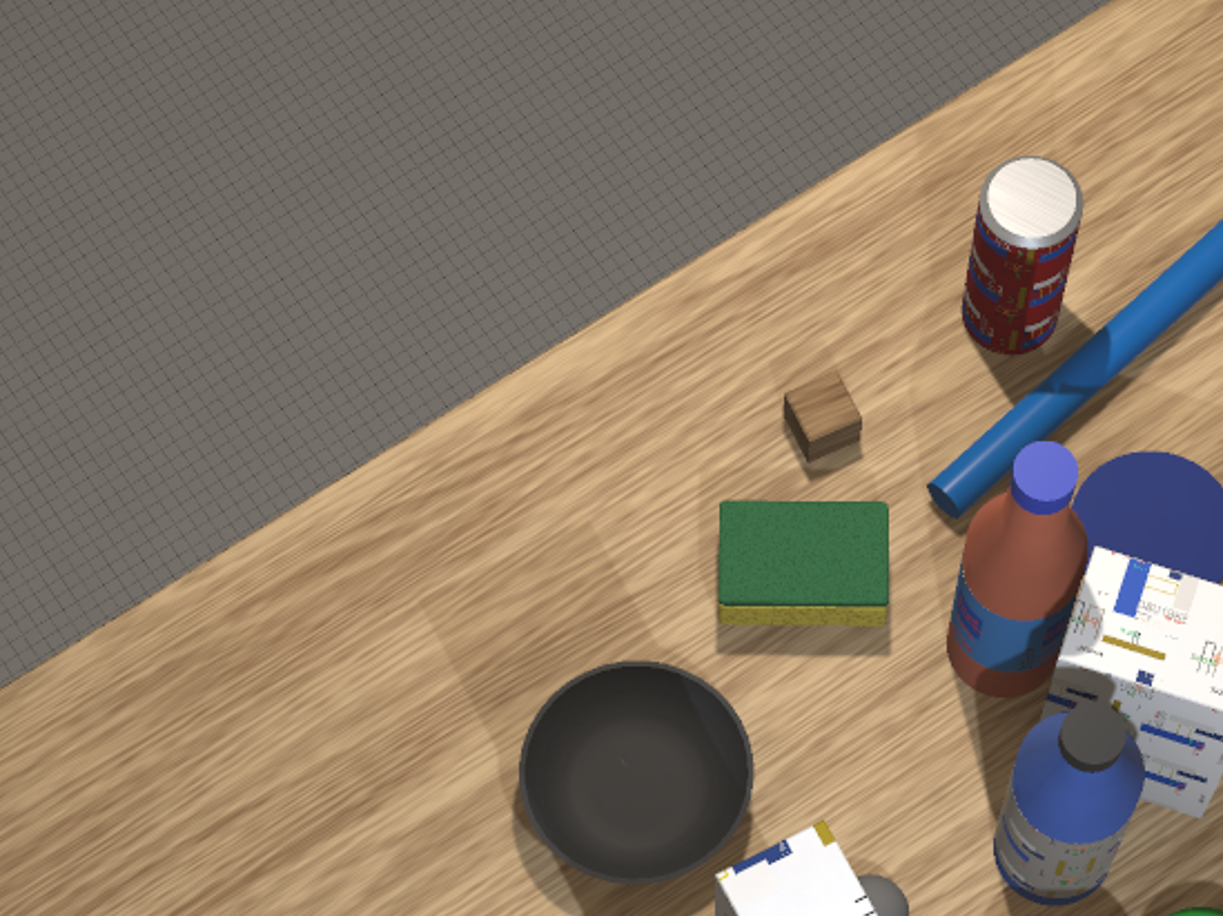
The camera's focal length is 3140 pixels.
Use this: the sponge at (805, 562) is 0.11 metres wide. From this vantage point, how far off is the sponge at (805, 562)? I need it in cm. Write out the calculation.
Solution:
True size = 11.0 cm (from the question)
Edge pixels: (720, 563), (887, 563)
Size in pixels = 887 - 720 = 167 px
Depth = focal length * true size / size in pixels = 3140 * 11.0 / 167 = 206.8 cm
